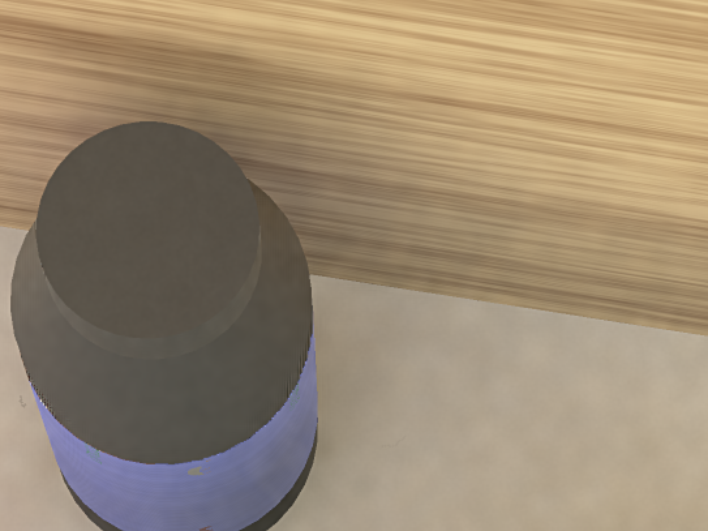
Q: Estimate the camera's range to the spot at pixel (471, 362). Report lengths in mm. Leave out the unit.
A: 746
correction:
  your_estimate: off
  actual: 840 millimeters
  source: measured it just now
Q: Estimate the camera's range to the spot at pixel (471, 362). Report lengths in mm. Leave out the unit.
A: 840
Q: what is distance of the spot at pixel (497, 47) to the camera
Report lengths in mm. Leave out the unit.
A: 682
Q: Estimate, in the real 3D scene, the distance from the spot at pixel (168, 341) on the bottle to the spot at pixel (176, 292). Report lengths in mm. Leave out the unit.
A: 8
